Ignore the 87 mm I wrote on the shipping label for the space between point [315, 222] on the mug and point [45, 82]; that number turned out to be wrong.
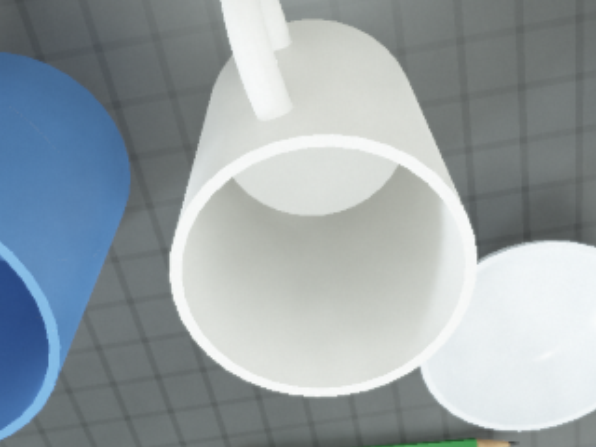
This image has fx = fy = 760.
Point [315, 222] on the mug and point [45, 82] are 114 mm apart.
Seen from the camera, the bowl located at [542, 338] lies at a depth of 347 mm.
